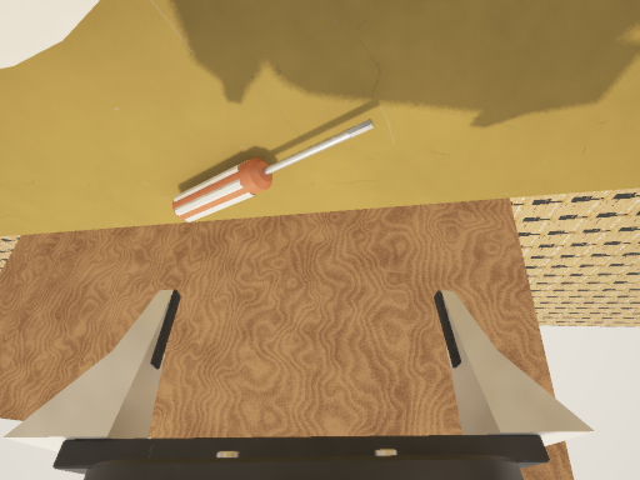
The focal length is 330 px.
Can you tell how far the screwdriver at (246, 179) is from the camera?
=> Approximately 15.4 cm.
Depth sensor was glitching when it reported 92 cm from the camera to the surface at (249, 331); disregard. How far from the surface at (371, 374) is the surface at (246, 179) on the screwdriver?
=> Approximately 30.9 cm.
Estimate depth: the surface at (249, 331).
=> Approximately 44.5 cm.
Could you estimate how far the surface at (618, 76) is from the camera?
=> Approximately 11.1 cm.
